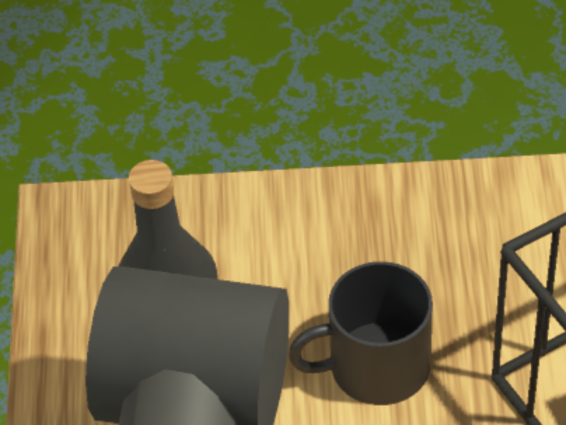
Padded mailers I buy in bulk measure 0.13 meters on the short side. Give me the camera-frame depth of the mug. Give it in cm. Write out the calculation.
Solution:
Real span ≈ 9.4 cm
Opposite edges: (328, 306), (430, 358)
Span in pixels = √((430 - 328)² + (358 - 306)²) = 114 px
Focal length ≈ 1910 px
Depth = focal length × real span / span in pixels = 1910 × 9.4 / 114 = 157.5 cm
